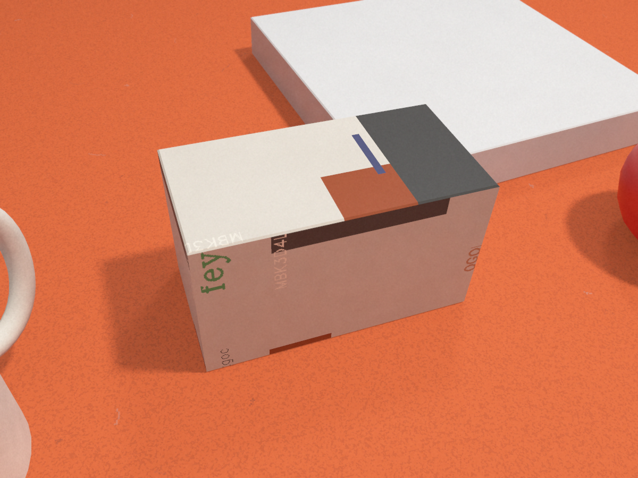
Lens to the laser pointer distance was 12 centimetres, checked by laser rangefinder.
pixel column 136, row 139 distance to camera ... 40 centimetres
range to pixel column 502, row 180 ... 37.9 centimetres
